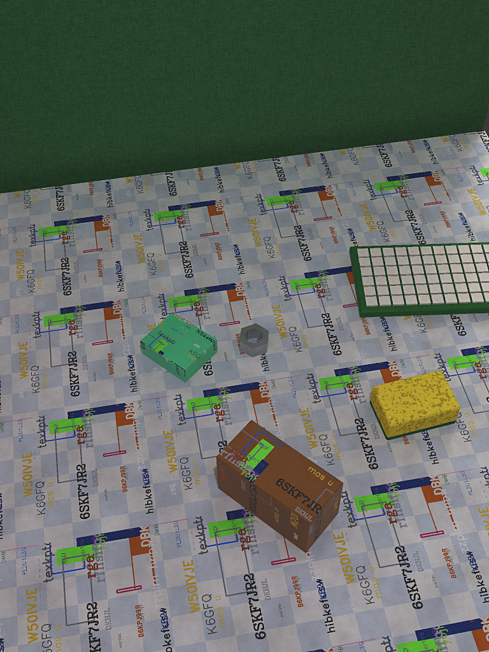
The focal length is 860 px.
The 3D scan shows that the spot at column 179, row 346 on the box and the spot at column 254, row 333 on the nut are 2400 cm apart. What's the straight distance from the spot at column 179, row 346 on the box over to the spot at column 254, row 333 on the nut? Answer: 2400 cm can't be right. It looks like about 11 cm.
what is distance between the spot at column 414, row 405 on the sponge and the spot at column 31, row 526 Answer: 49.6 cm
